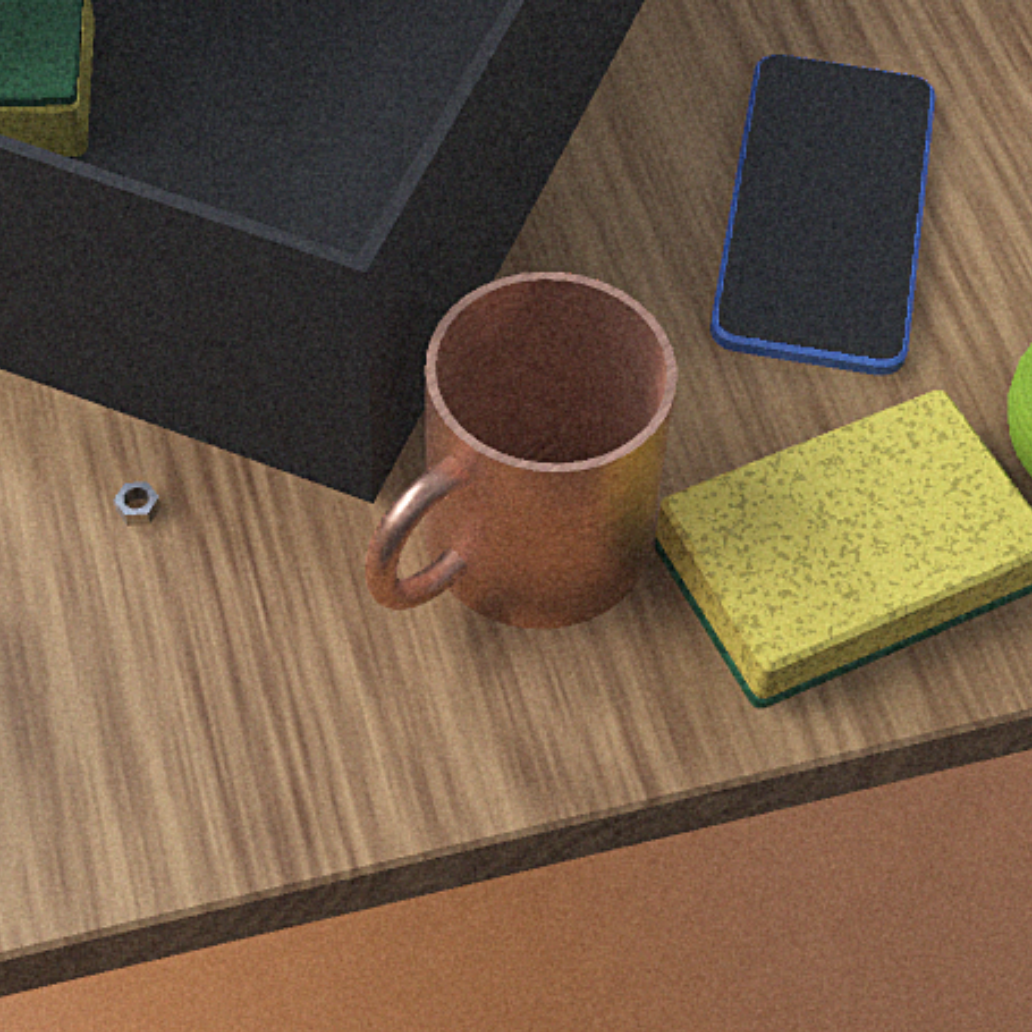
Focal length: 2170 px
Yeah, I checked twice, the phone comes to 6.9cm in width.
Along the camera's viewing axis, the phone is 79.9cm out.
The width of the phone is 6.9cm.
